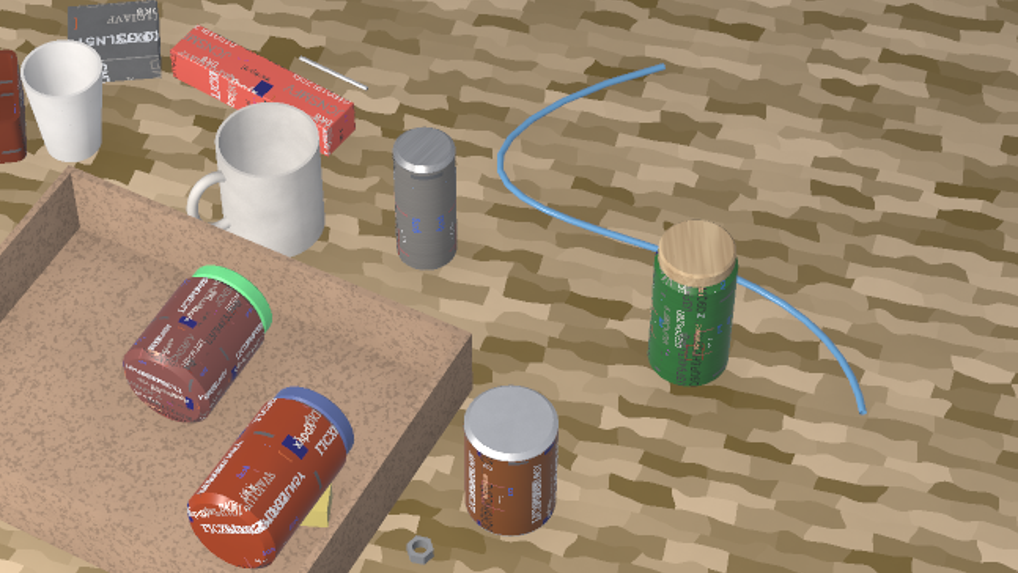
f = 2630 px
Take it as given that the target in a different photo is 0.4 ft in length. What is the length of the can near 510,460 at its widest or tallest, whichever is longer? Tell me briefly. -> I'd put the can near 510,460 at 0.4 ft.
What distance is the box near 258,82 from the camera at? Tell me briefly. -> It's about 7.9 ft away.
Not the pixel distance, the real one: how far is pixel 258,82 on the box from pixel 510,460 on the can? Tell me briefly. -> About 1.7 ft apart.
